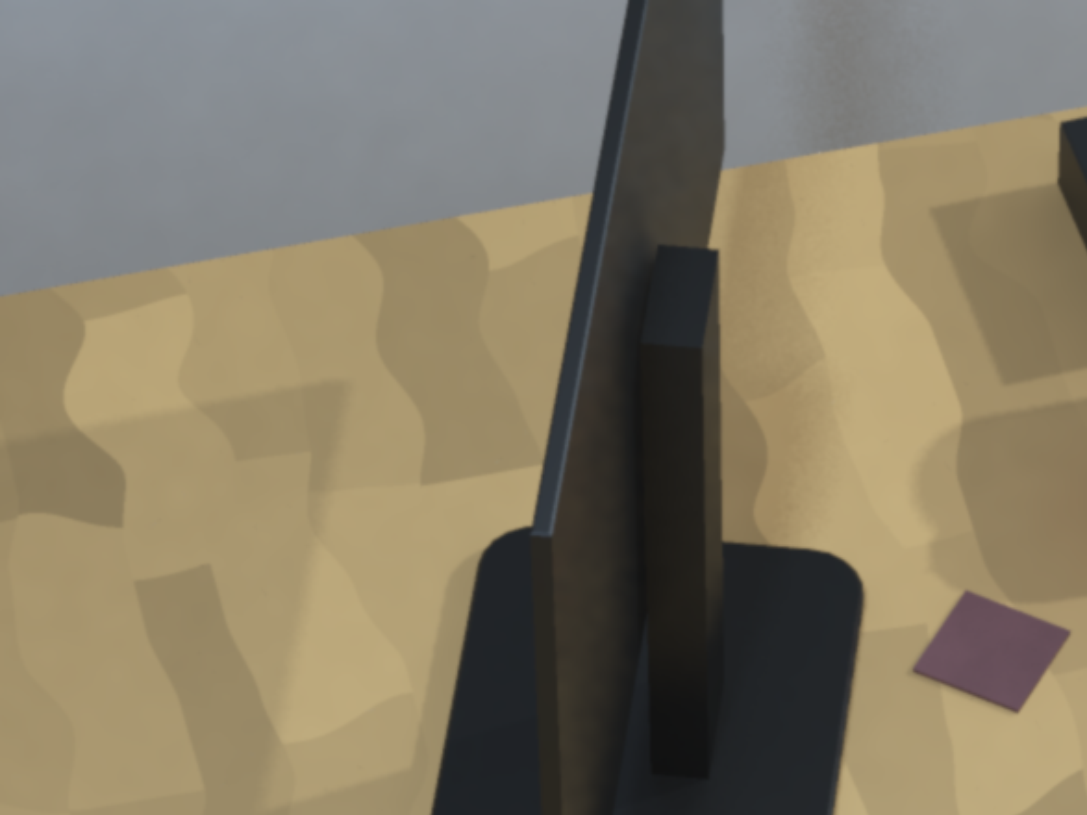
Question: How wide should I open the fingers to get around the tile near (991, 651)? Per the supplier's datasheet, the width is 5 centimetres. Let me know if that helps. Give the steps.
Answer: Real span ≈ 5.0 cm (your figure)
There's nothing to calculate: the width is 5.0 cm.
